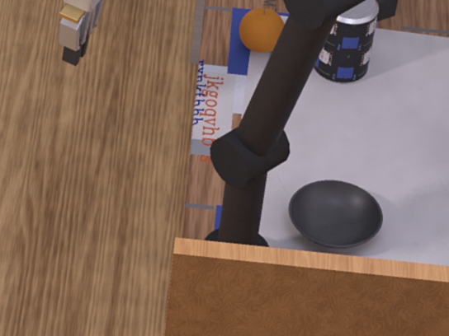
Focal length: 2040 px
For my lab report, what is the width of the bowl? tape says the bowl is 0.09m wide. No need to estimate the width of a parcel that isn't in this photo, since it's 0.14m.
0.09m
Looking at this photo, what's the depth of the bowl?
1.98m
